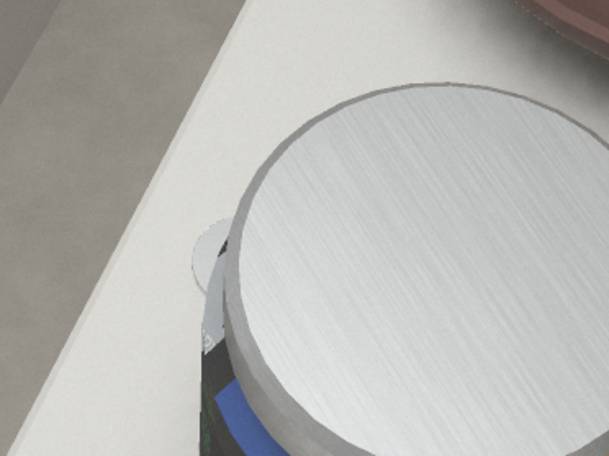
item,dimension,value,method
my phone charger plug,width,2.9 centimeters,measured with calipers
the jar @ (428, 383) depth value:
25.8 centimeters
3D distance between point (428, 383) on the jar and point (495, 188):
3.2 centimeters
